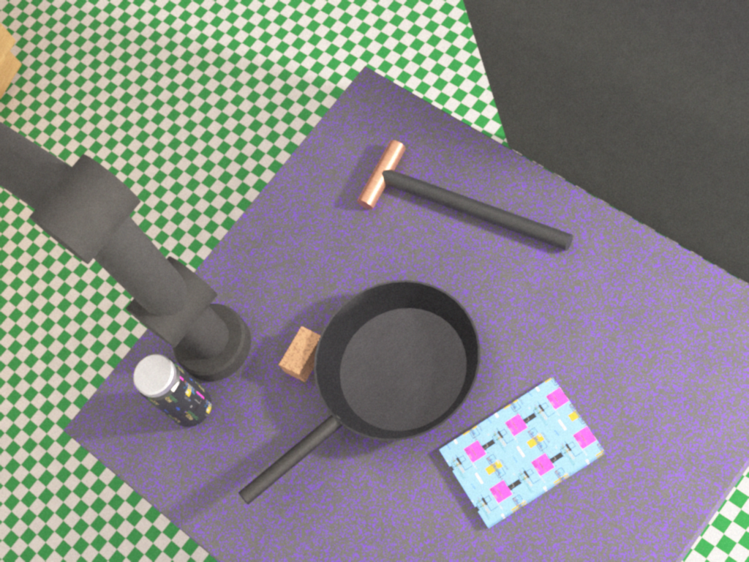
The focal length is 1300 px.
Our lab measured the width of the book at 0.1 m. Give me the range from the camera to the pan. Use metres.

1.47 m.

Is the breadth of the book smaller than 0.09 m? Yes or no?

No.

